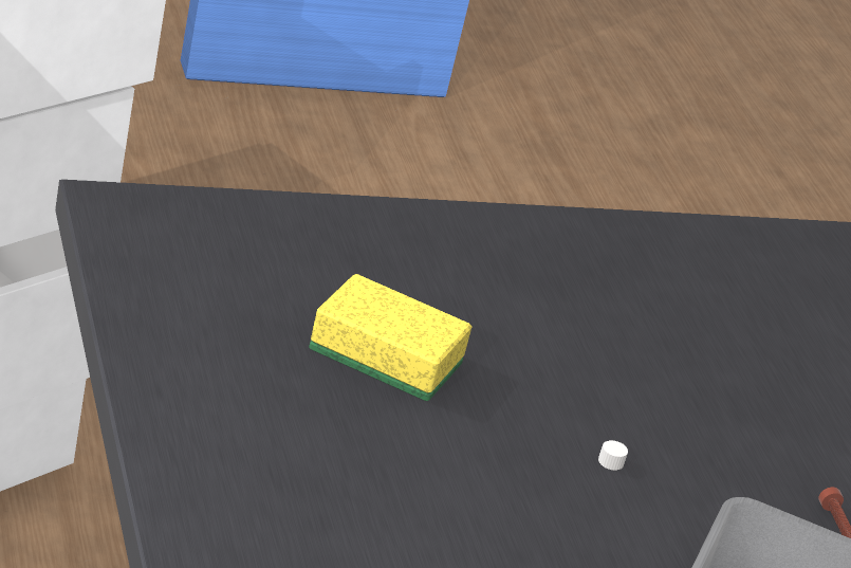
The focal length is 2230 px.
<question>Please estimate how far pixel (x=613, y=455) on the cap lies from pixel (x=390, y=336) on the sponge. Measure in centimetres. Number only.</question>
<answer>17</answer>
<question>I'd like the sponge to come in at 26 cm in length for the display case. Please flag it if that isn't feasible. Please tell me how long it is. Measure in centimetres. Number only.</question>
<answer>10</answer>
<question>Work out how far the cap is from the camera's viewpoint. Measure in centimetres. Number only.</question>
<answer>148</answer>
